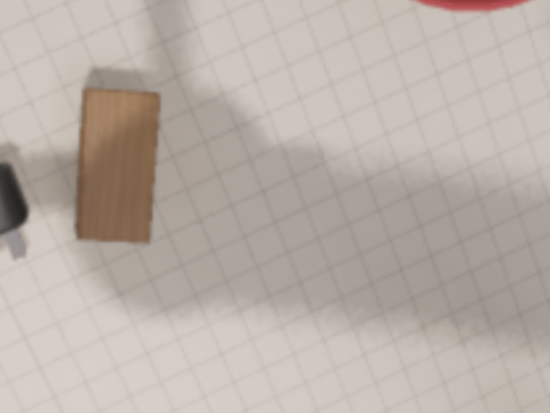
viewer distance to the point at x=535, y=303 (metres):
0.383
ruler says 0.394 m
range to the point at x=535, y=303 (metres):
0.394
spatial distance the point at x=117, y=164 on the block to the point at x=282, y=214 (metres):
0.093
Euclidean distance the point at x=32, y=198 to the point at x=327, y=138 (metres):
0.137
